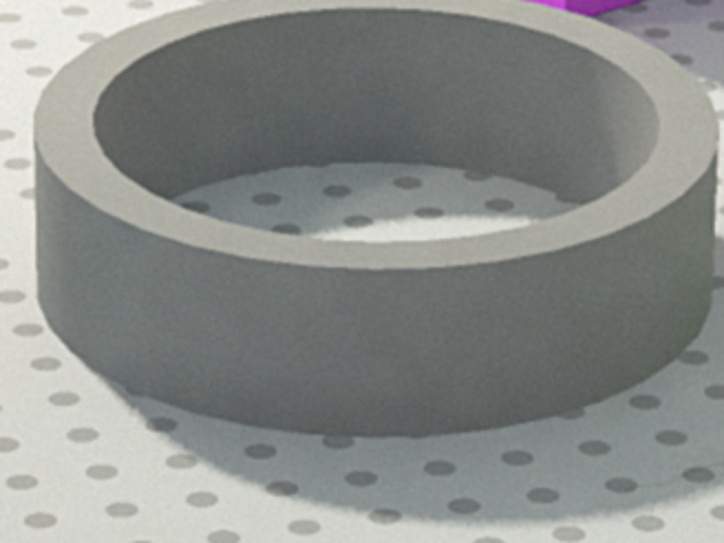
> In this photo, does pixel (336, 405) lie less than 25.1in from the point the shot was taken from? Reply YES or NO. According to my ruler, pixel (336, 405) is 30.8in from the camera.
NO.
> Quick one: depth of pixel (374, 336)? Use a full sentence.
Measured from the camera, pixel (374, 336) is 30.6in away.
